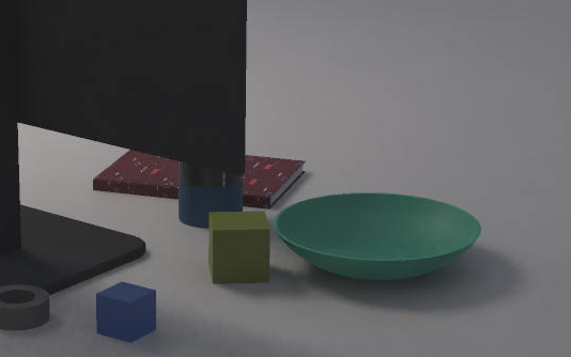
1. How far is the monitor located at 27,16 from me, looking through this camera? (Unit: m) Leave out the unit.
1.7
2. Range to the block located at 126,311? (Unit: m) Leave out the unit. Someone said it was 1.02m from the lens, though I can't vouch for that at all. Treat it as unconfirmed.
1.59
